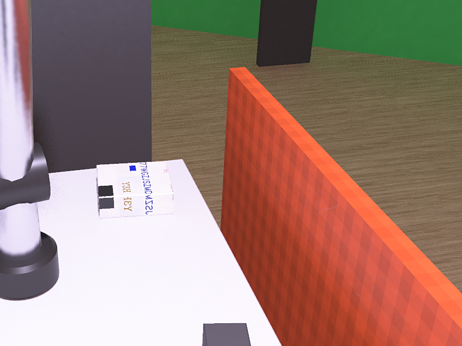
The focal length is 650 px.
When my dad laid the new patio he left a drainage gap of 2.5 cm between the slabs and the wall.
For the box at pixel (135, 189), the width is 8.1 cm.
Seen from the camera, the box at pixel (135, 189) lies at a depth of 70.2 cm.
